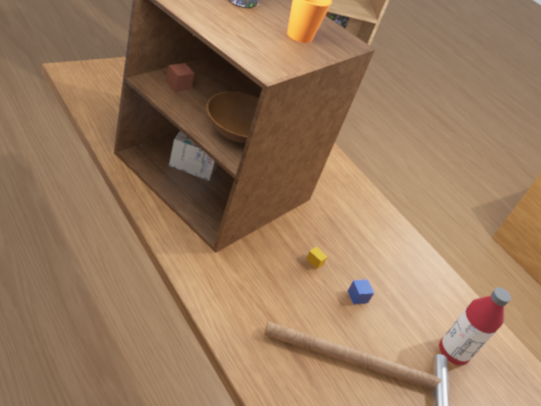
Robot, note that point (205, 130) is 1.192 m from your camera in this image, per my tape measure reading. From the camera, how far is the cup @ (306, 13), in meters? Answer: The depth is 1.078 m.
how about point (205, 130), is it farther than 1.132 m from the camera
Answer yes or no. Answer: yes
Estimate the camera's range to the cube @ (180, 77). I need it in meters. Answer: 1.237 m from the camera.
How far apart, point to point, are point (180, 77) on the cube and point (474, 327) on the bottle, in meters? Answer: Straight line: 0.766 m.
